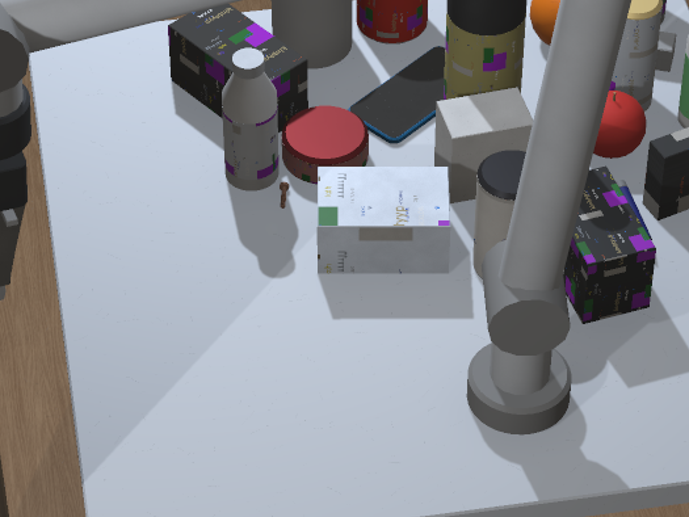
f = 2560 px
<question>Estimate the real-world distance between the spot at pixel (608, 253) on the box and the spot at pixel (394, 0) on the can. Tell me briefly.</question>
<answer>Around 1.4 ft, point to point.</answer>
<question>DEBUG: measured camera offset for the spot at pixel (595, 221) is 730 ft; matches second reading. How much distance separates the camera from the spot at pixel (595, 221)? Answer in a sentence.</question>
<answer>I think there's been a mix-up: it looks like 7.7 ft, not 730 ft.</answer>
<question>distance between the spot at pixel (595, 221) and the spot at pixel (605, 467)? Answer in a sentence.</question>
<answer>I get 0.8 ft.</answer>
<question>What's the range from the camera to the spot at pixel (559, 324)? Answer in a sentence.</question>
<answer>That's 7.1 ft.</answer>
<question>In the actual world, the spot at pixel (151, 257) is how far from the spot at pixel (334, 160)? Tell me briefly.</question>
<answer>0.7 ft or so.</answer>
